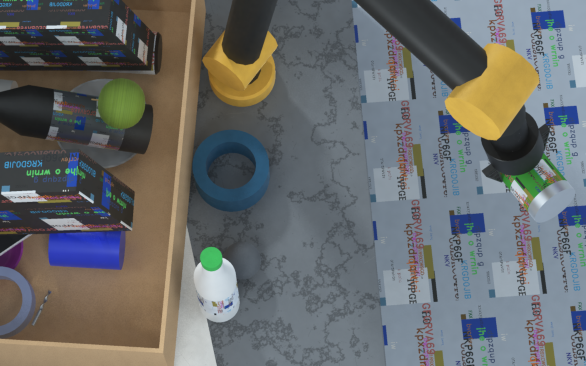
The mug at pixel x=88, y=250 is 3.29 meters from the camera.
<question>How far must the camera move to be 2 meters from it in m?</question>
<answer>1.29</answer>
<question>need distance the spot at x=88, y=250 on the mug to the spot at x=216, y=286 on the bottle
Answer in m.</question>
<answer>0.31</answer>
